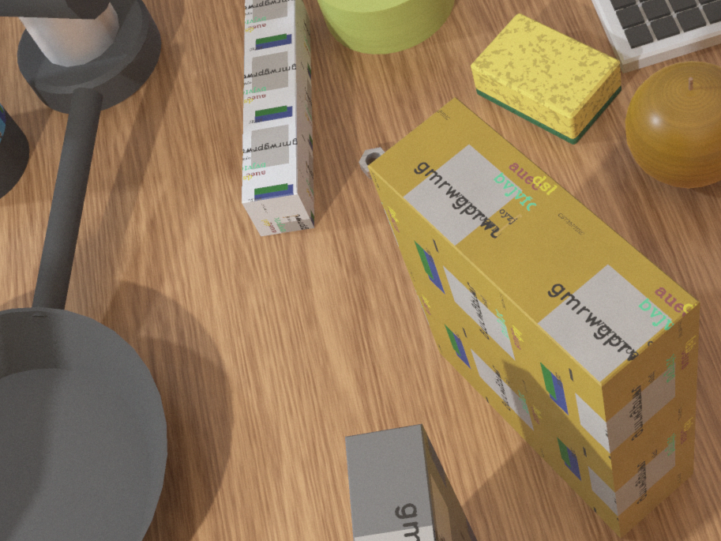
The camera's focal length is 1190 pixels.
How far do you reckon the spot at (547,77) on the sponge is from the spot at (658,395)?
about 12.7 inches

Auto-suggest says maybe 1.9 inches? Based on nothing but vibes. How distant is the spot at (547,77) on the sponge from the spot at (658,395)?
about 12.7 inches

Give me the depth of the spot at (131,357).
about 30.4 inches

